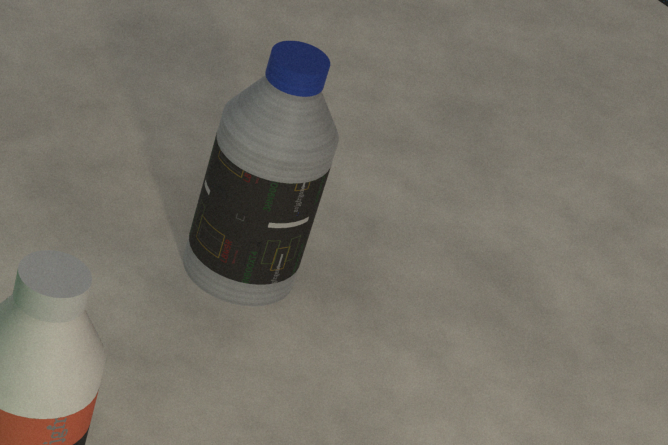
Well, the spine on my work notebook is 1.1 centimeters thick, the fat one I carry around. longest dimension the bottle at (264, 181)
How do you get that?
Depth ≈ 100.1 cm
Edge pixels: (227, 301), (306, 42)
Size in pixels = √((306 - 227)² + (301 - 42)²) = 271 px
Focal length ≈ 1980 px
True size = depth × size in pixels / focal length = 100.1 × 271 / 1980 = 13.7 cm
